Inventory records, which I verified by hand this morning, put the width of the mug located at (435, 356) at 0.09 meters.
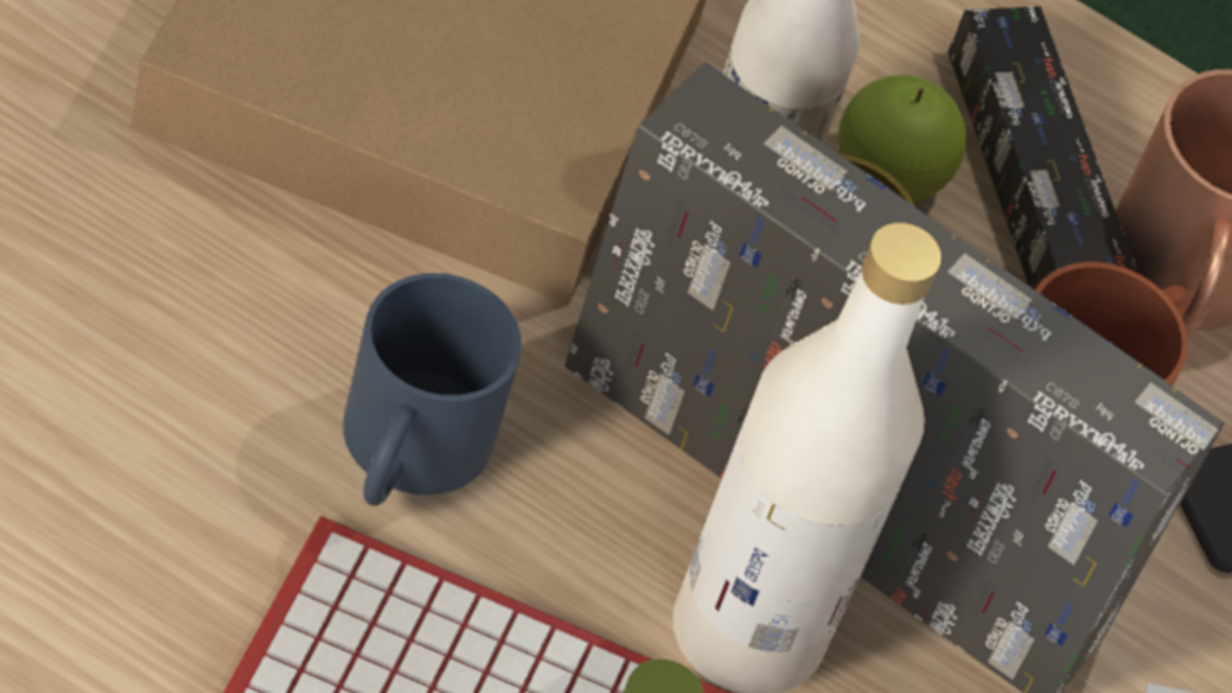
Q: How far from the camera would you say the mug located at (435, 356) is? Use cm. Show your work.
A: Real size ≈ 9.0 cm (from the question)
Edges: (352, 376), (505, 411)
Size in the image = √((505 - 352)² + (411 - 376)²) = 157 px
Focal length ≈ 3730 px
Depth = focal length × real size / size in the image = 3730 × 9.0 / 157 = 213.8 cm
